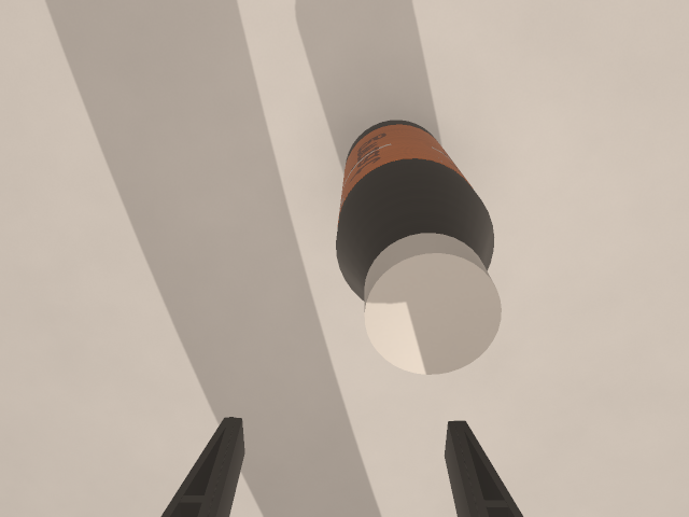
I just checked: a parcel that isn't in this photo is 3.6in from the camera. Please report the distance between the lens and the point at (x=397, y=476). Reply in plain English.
The depth is 12.7in.
